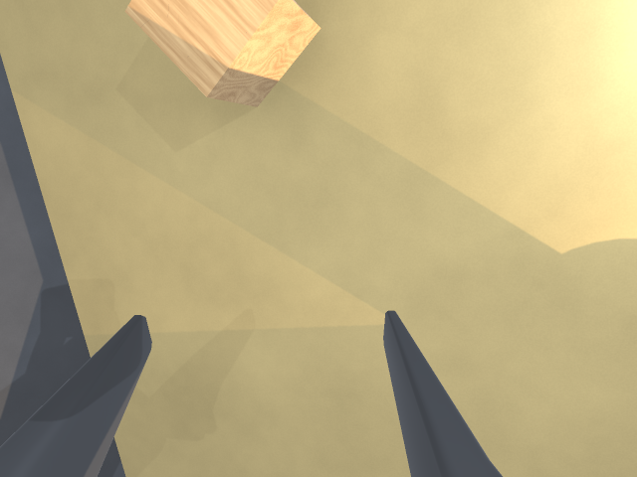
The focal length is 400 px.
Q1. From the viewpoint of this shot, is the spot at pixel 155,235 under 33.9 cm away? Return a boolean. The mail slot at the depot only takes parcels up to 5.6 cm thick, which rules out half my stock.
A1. True

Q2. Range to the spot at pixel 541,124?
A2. 16 cm

